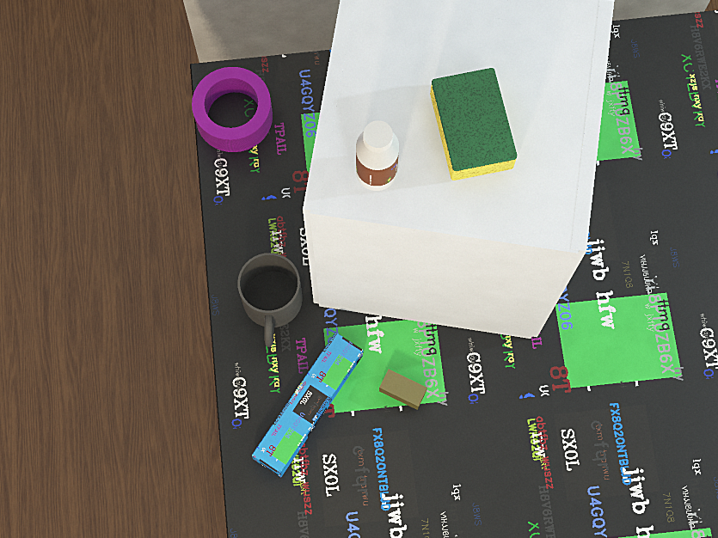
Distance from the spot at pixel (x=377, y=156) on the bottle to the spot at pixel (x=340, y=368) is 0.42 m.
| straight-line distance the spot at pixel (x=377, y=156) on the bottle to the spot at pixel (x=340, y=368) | 0.42 m |
